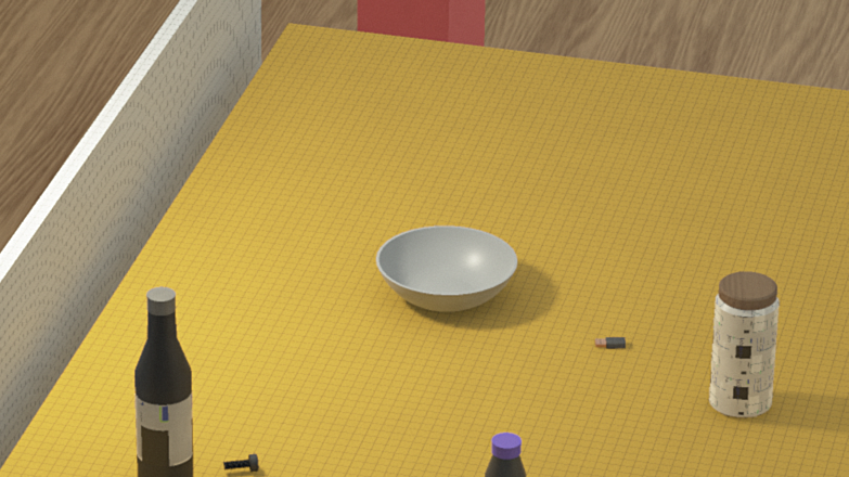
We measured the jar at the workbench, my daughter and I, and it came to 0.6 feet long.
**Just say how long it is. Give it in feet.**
0.6 feet

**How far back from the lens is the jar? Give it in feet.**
approx. 15.3 feet

